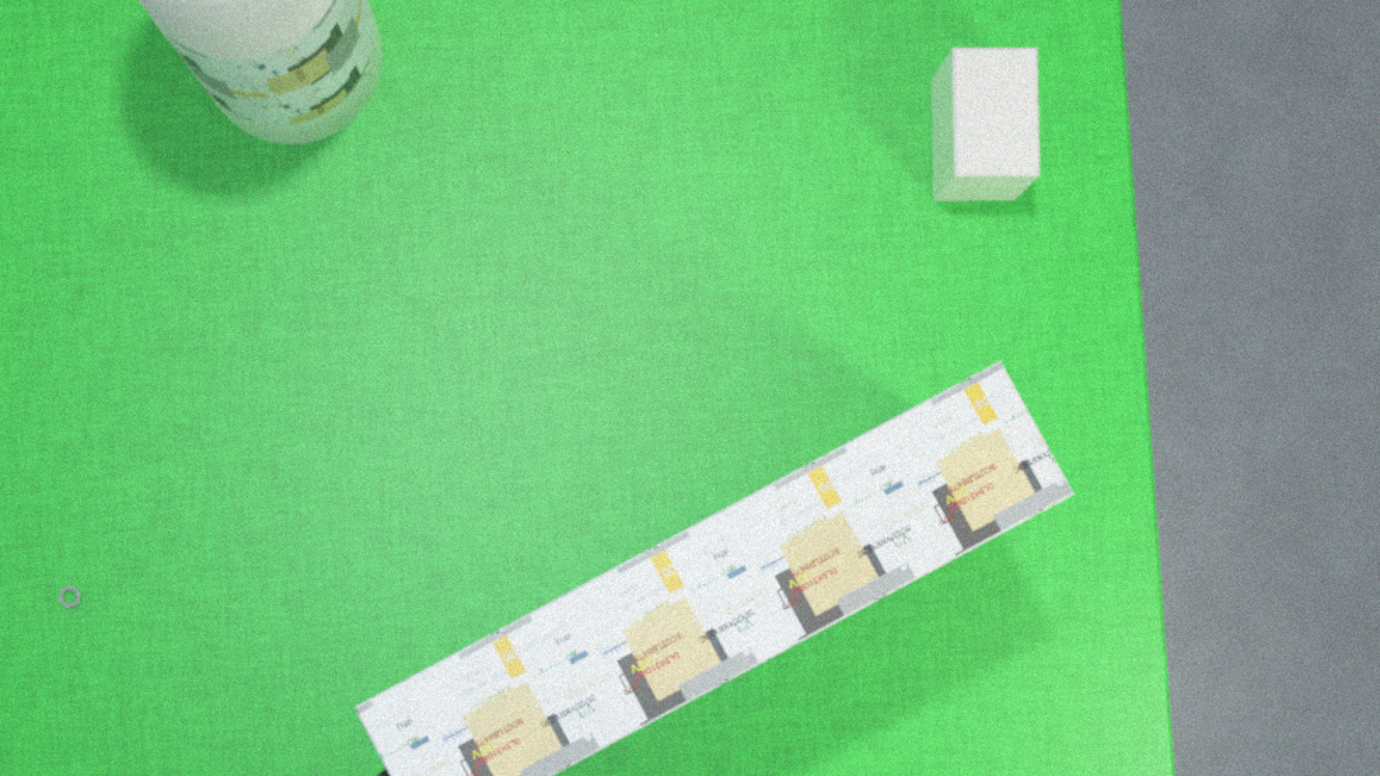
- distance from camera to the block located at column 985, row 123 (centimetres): 93.5
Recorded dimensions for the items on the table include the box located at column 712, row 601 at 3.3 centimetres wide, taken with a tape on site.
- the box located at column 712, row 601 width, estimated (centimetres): 3.3
